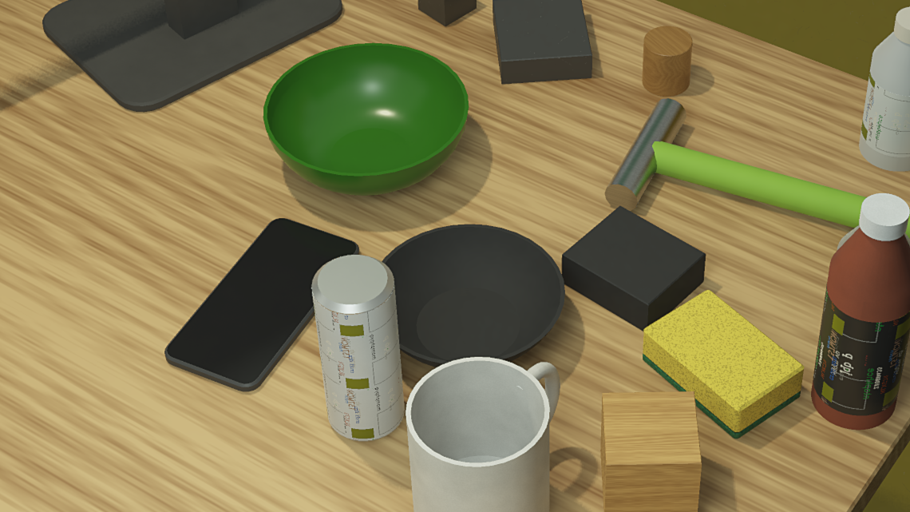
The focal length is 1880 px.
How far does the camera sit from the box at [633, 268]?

~1.35 meters

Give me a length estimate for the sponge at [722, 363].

~0.1 meters

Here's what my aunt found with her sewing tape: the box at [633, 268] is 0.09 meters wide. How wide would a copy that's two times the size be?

0.18 meters

